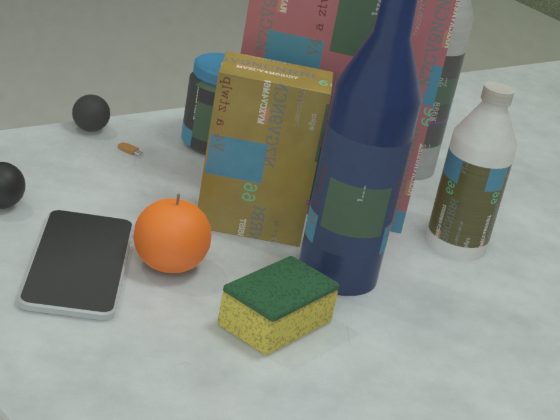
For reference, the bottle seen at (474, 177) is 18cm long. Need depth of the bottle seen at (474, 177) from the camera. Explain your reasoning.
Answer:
True size = 18.0 cm (your figure)
Endpoints: (451, 258), (500, 83)
Size in the image = sqrt((500 - 451)^2 + (258 - 83)^2) = 182 px
Focal length: about 1120 px
Distance = focal length * true size / size in the image = 1120 * 18.0 / 182 = 110.8 cm
